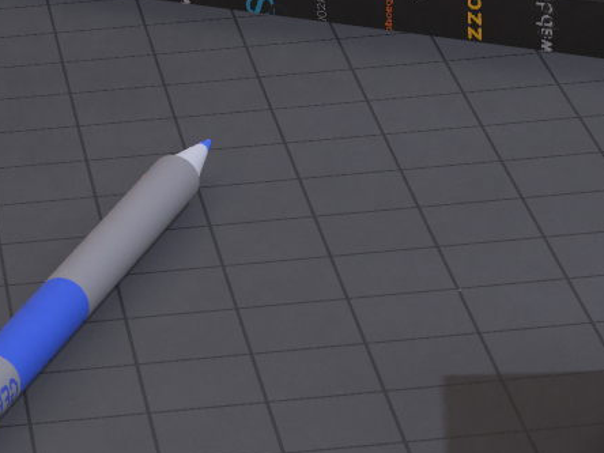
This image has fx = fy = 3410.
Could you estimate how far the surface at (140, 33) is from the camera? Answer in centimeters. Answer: 59 cm
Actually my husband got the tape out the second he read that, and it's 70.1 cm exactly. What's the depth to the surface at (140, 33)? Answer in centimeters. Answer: 70.1 cm
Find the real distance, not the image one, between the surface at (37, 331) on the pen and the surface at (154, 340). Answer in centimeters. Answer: 2.4 cm
